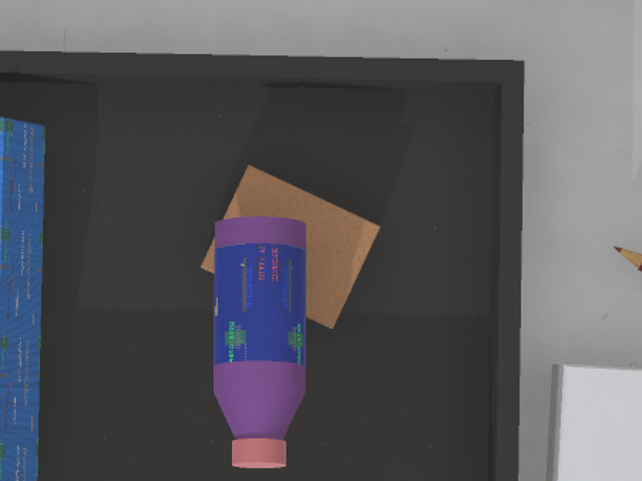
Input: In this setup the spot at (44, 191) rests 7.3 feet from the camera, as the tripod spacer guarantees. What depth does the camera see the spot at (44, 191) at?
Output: The camera is 7.3 feet from the spot at (44, 191).
